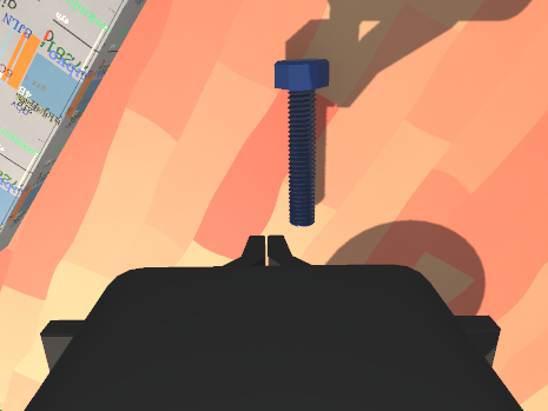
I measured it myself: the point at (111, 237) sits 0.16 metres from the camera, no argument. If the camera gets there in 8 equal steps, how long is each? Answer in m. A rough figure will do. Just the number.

0.02

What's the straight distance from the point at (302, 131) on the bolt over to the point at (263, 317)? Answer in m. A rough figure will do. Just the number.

0.09

